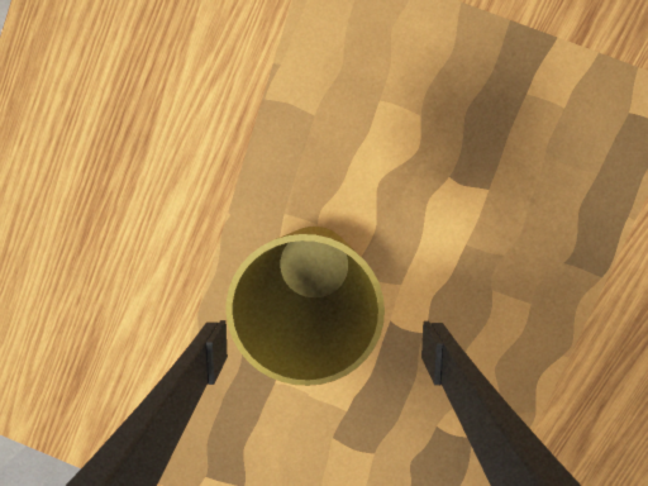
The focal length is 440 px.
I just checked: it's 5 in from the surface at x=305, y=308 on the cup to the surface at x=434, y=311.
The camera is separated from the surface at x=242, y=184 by 16 in.
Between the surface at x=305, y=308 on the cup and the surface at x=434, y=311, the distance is 5 in.
